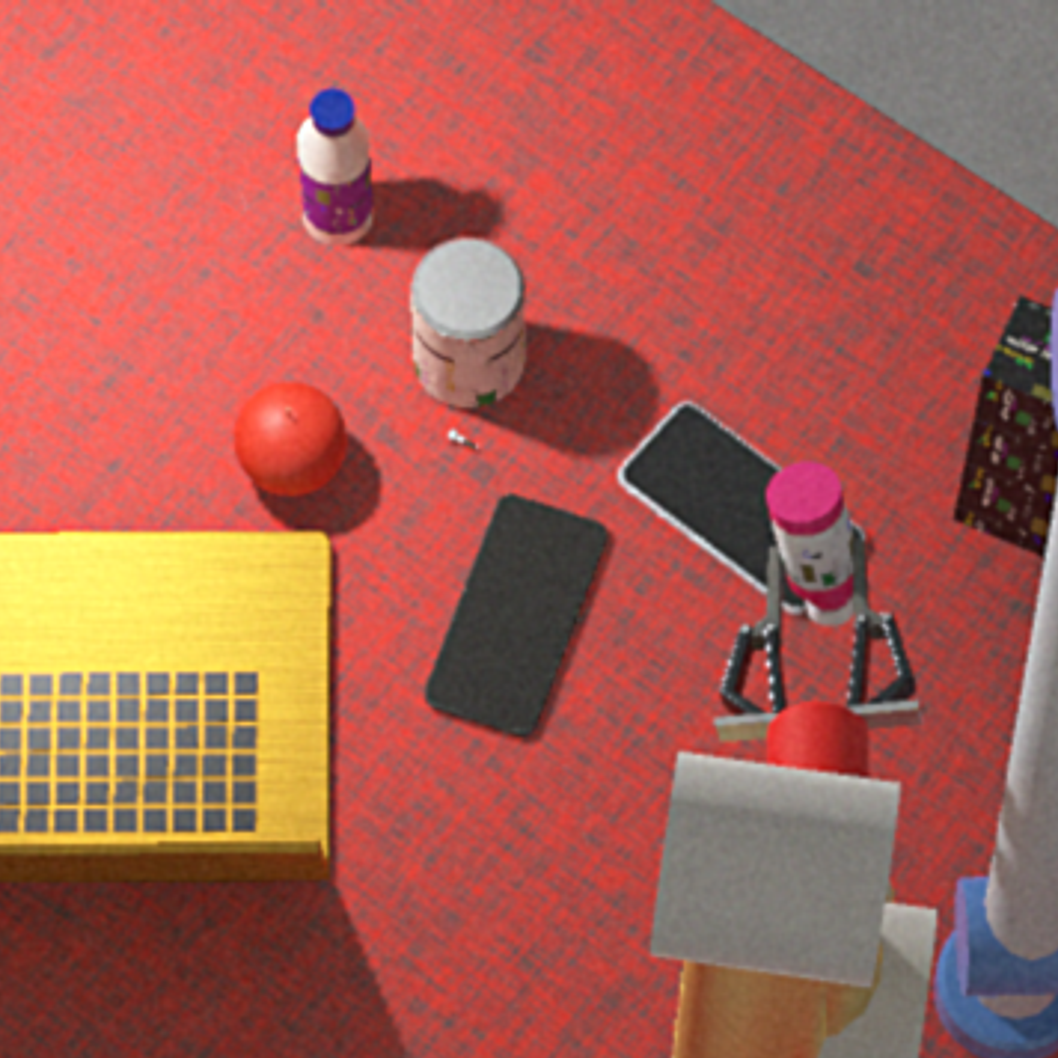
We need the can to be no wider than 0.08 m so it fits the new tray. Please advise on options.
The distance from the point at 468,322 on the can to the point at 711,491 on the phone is 0.2 m.
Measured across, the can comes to 0.07 m.
